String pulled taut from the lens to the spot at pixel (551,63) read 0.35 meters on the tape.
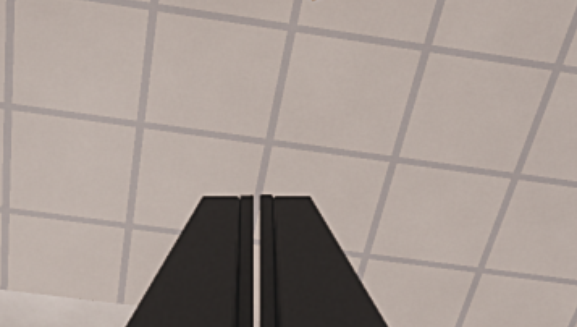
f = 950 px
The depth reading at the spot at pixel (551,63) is 0.35 meters.
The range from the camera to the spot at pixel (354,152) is 0.37 meters.
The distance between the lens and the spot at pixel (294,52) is 0.344 meters.
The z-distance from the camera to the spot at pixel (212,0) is 0.332 meters.
